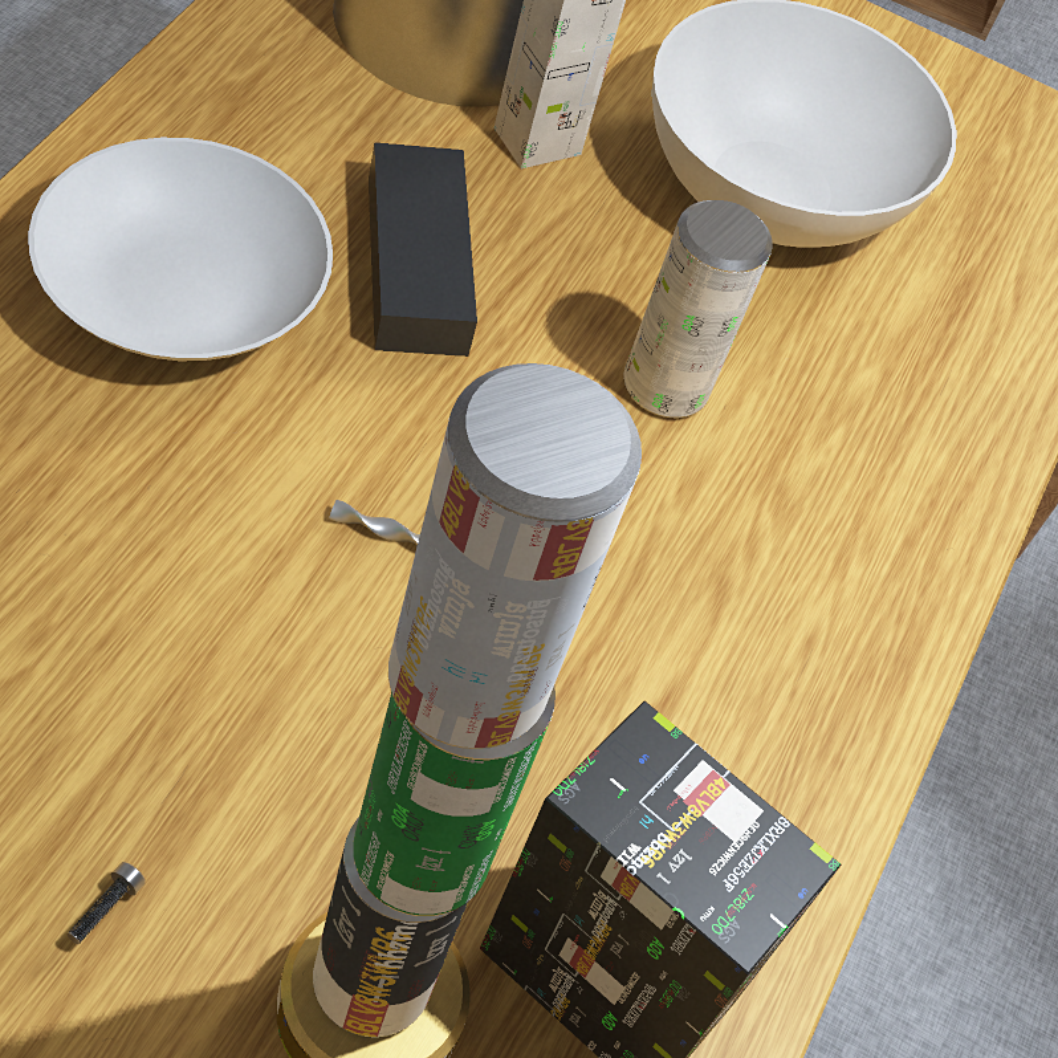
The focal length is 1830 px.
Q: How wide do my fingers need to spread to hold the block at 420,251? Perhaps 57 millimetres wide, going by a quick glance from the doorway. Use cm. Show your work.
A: Depth ≈ 108.1 cm
Opposite edges: (372, 251), (471, 247)
Size in pixels = √((471 − 372)² + (251 − 247)²) = 99 px
Physical size = depth × size in pixels / focal length = 108.1 × 99 / 1830 = 5.8 cm
